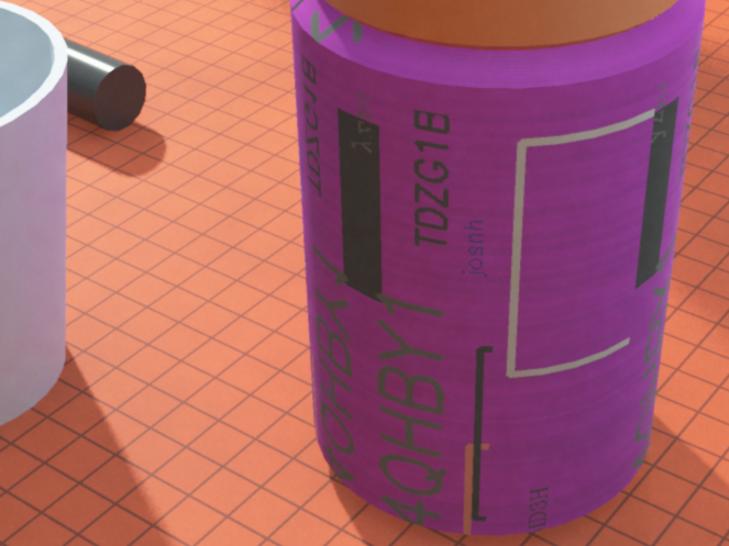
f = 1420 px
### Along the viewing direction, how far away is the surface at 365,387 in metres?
About 0.326 m

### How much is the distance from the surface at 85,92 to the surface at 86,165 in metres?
About 0.026 m

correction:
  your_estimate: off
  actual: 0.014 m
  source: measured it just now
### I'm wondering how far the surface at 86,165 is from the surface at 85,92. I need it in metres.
0.014 m

